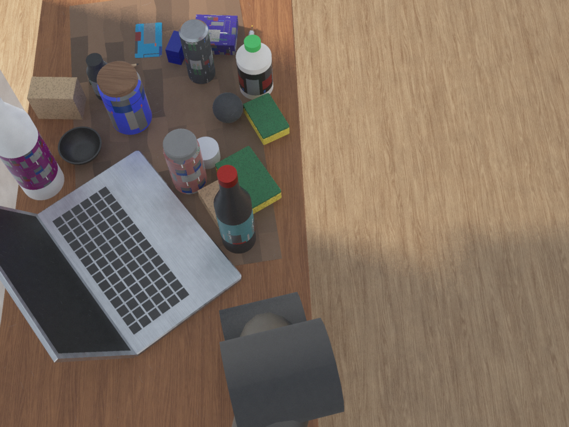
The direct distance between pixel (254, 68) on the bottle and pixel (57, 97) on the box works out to 0.37m.
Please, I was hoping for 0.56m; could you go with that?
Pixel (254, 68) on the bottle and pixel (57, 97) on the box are 0.37m apart.
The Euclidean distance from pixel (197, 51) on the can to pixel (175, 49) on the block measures 0.1m.
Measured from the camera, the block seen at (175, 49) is 1.44m away.
